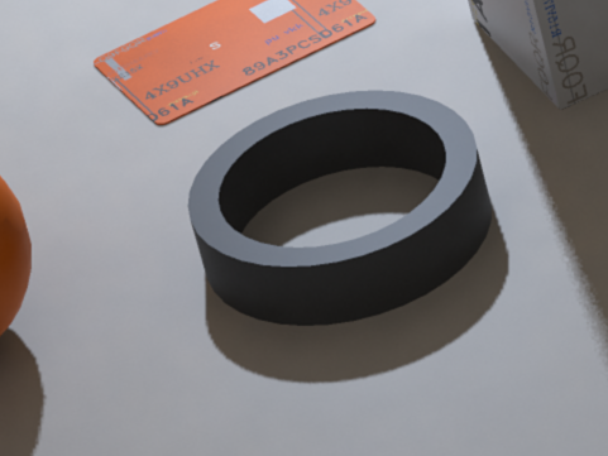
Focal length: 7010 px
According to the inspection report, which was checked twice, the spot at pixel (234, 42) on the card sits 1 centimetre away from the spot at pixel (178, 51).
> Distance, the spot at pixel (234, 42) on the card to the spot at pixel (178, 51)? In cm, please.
1 centimetre
